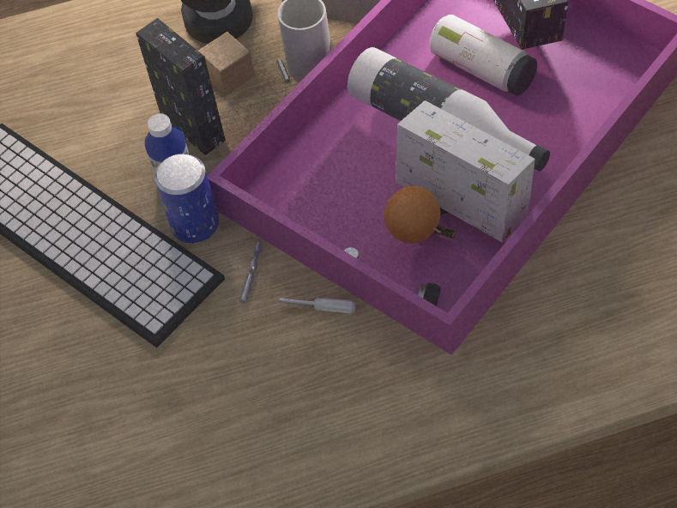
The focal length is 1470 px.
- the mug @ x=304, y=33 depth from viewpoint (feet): 6.8
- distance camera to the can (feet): 6.2
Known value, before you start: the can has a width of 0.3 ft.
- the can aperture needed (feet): 0.3
